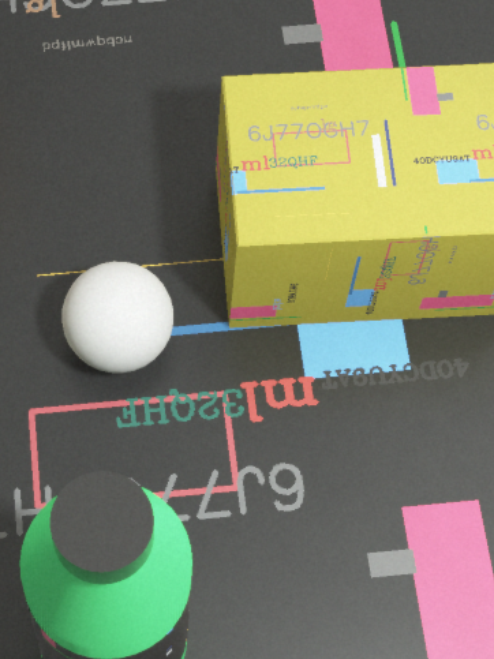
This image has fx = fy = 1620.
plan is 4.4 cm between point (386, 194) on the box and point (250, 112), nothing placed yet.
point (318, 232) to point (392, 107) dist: 6.1 cm
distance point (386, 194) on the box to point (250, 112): 6 cm
